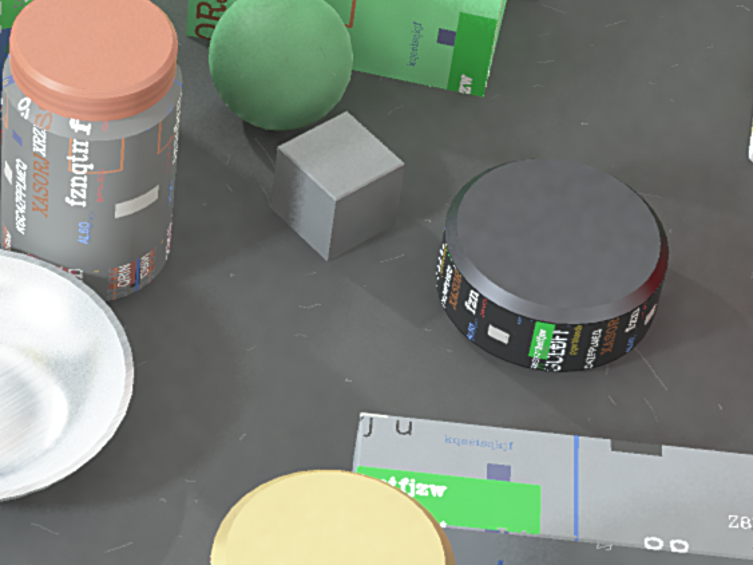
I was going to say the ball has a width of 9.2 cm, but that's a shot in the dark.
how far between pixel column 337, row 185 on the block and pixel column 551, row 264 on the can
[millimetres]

86 millimetres.

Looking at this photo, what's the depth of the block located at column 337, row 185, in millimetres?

1046 millimetres.

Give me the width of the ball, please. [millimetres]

56 millimetres.

